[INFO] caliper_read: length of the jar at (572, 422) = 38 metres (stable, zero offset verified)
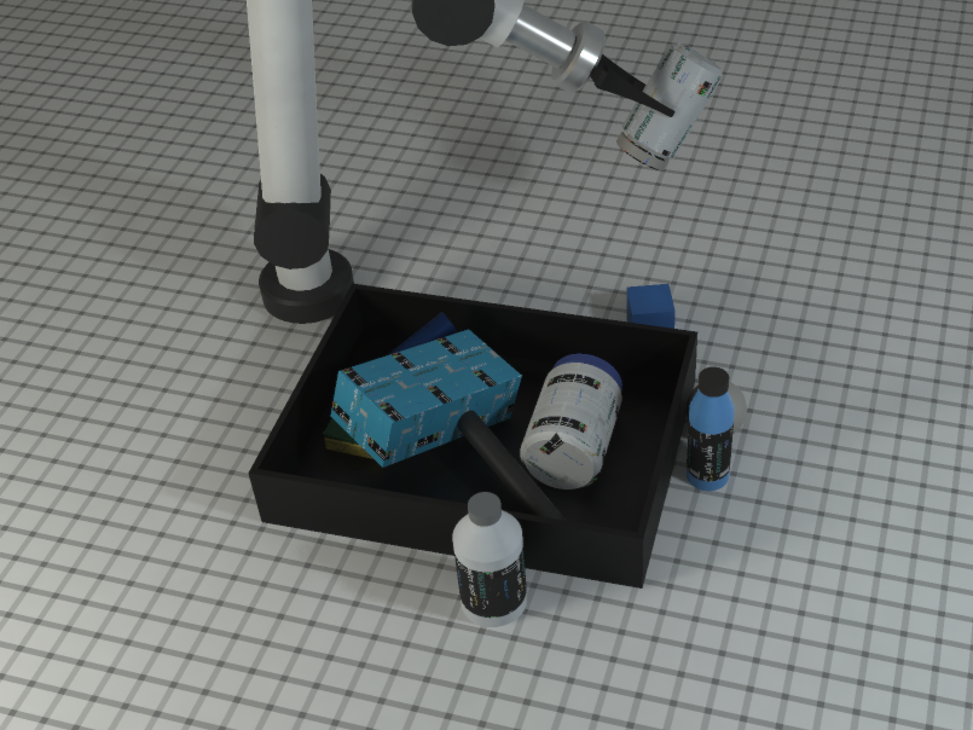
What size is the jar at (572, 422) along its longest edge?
About 0.15 metres, going by the photo. Is 38 metres a typo?
